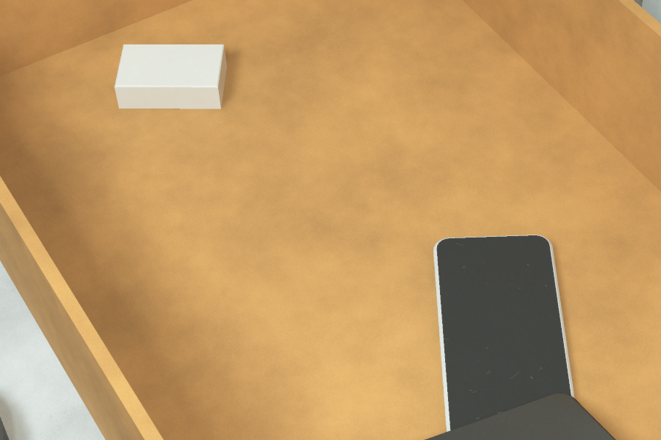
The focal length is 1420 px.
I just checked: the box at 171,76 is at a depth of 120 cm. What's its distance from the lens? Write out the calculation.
Depth = 120.0 cm (from the question)
Answer: 120.0 cm
